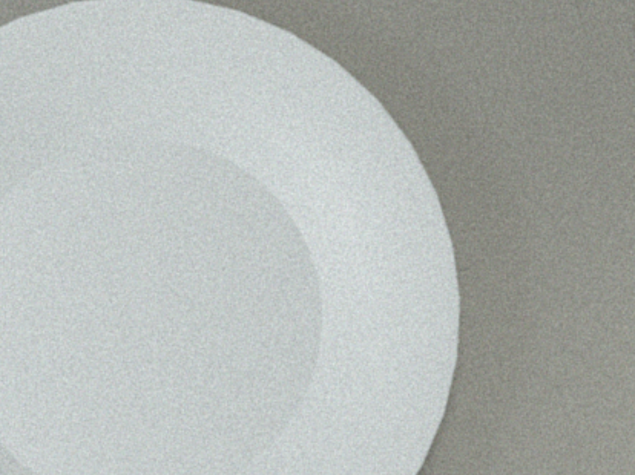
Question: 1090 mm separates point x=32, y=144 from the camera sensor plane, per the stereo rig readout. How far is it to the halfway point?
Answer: 545 mm

